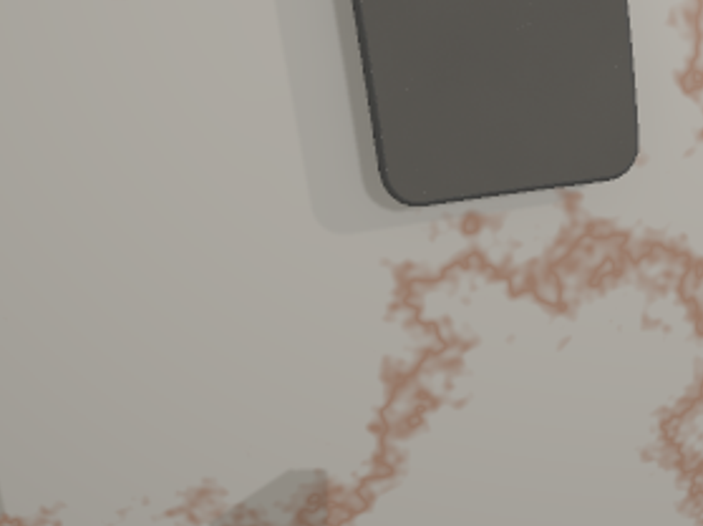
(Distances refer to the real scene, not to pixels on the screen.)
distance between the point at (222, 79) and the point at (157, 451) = 11.7 cm
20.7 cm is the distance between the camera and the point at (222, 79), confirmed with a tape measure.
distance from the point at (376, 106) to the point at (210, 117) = 4.3 cm
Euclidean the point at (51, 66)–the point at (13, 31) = 1.4 cm
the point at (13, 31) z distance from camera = 19.9 cm
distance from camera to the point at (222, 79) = 20.7 cm
